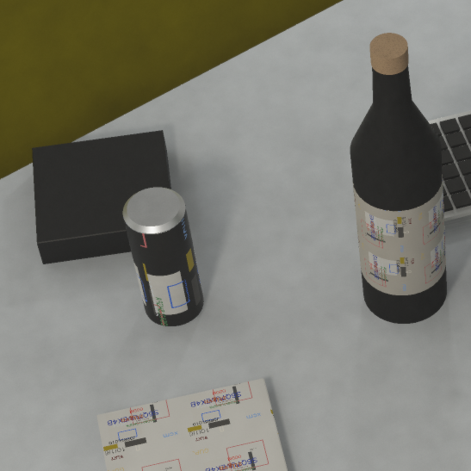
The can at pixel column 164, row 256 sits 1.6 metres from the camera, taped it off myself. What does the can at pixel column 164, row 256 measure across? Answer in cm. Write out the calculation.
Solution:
Distance = 160.0 cm, as given
Opposite edges: (134, 263), (194, 250)
Size in the image = √((194 - 134)² + (263 - 250)²) = 61 px
Focal length ≈ 1910 px
Physical size = distance · size in the image / focal length = 160.0 · 61 / 1910 = 5.1 cm
